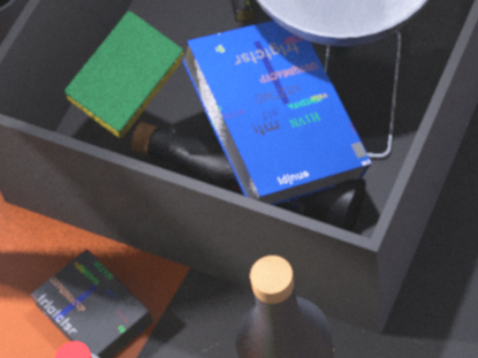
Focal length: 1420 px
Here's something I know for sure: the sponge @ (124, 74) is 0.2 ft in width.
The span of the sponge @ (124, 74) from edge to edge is 0.2 ft.
